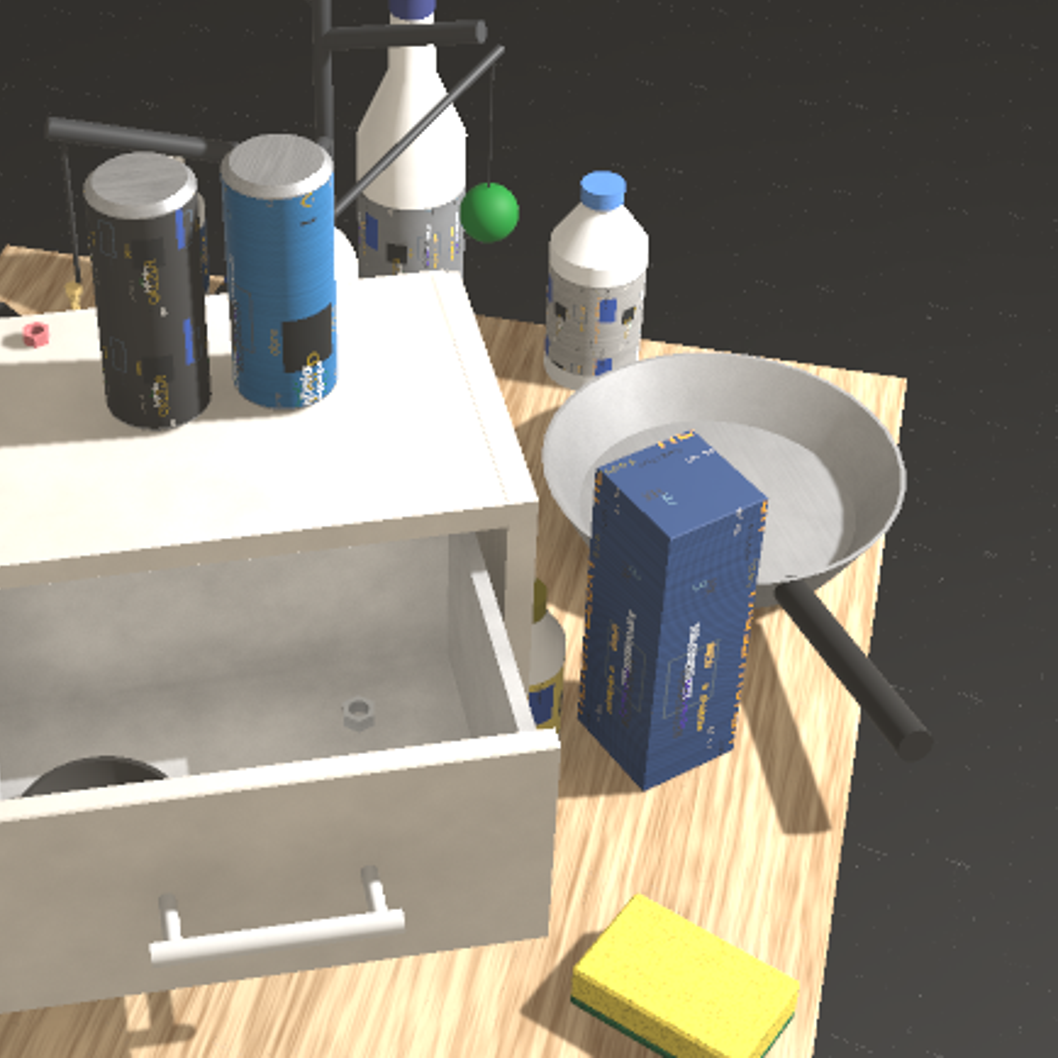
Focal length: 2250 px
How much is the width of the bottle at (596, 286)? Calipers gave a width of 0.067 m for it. 0.067 m
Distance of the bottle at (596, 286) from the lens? 1.583 m
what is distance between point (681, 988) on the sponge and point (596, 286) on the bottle 0.554 m
